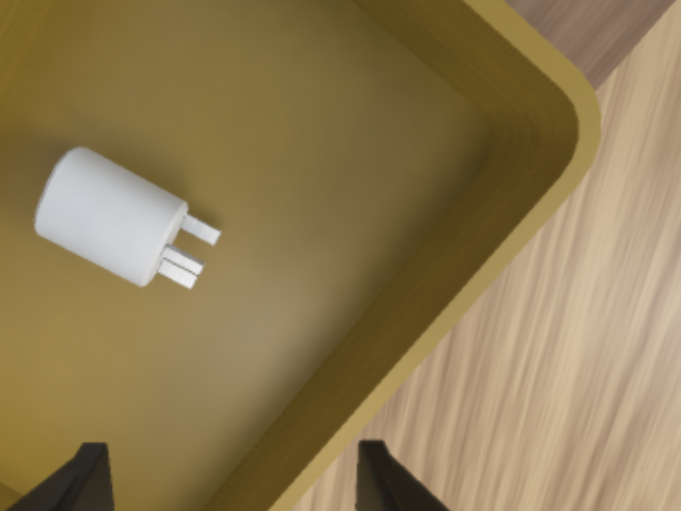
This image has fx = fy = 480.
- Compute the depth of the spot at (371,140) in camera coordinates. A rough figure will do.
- 0.22 m.
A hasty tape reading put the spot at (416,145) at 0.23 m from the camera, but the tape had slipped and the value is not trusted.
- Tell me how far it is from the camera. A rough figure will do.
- 0.22 m.
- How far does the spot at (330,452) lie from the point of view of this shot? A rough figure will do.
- 0.18 m.
